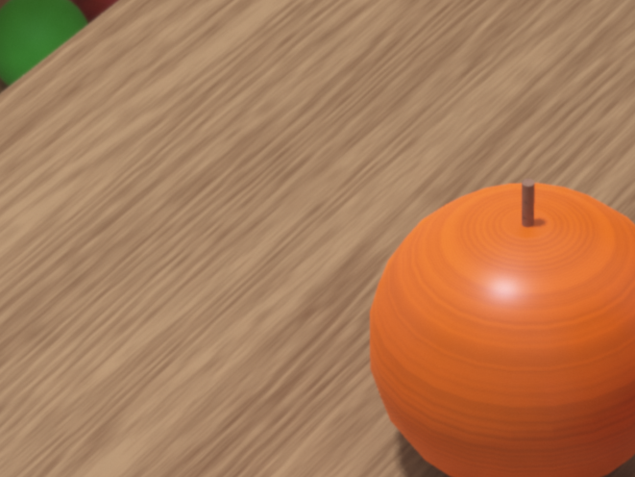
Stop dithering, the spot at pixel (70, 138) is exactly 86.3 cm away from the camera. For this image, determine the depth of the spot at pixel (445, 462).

The distance from the camera to the spot at pixel (445, 462) is 74.4 cm.

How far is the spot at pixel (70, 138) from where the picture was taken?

In camera coordinates, the spot at pixel (70, 138) has a depth of 86.3 cm.

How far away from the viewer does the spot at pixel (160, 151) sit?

Along the camera's viewing axis, the spot at pixel (160, 151) is 85.8 cm out.

